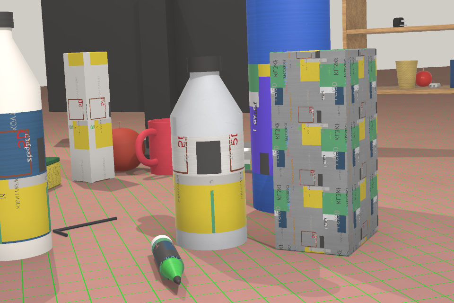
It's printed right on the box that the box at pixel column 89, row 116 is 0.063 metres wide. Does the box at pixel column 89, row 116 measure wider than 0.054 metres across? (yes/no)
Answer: yes
